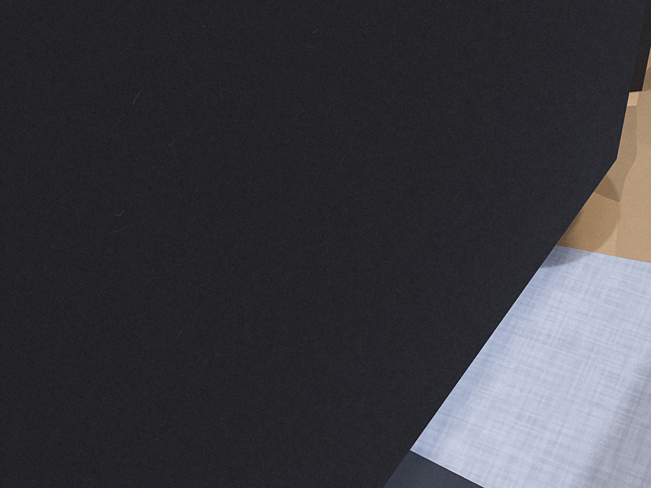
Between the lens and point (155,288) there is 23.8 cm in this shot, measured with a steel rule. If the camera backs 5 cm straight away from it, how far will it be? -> That comes to 28.8 cm.
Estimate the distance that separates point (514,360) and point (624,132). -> Straight line: 17.5 cm.
